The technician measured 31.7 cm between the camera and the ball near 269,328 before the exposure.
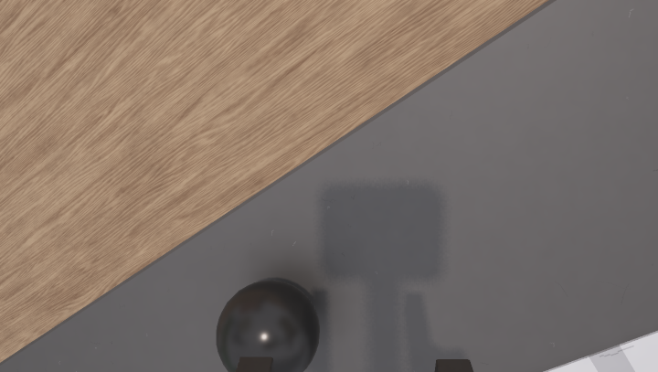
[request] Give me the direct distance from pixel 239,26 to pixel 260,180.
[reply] 41.7 cm
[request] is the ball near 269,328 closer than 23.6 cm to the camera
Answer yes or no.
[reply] no
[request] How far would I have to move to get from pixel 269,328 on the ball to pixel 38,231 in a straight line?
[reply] 158.5 cm
